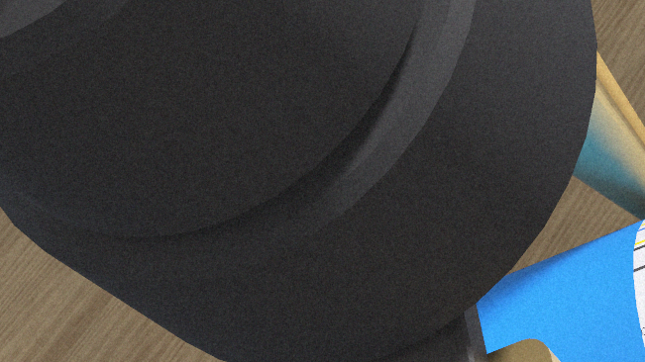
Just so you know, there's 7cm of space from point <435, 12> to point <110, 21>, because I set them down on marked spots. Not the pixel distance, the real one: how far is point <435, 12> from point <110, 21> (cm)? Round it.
7cm.
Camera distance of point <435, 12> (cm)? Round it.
52cm.
